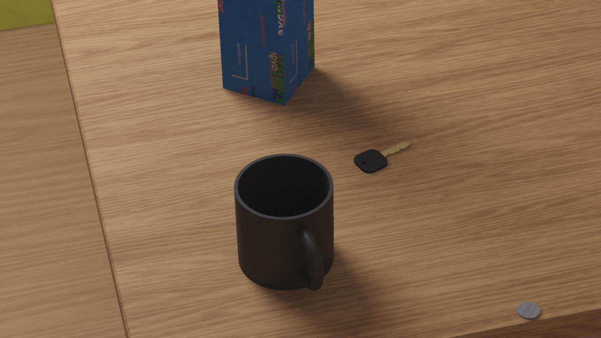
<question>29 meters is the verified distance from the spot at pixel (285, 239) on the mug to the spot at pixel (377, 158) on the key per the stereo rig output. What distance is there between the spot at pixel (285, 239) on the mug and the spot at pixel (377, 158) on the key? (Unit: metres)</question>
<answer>I think there's been a mix-up: it looks like 0.19 meters, not 29 meters.</answer>
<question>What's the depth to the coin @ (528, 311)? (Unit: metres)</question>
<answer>around 1.35 meters</answer>
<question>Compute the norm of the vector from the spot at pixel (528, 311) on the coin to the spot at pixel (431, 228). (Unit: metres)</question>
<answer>around 0.13 meters</answer>
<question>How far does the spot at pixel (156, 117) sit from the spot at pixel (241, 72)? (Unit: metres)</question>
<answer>around 0.09 meters</answer>
